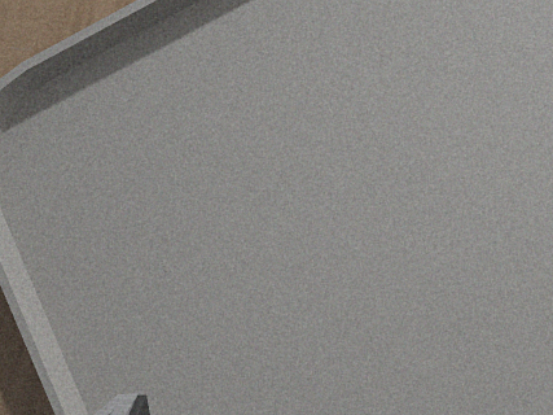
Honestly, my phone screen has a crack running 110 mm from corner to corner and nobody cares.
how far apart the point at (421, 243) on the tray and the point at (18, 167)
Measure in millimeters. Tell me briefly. Roughly 172 mm in a straight line.
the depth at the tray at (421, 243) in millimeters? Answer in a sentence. The depth is 252 mm.
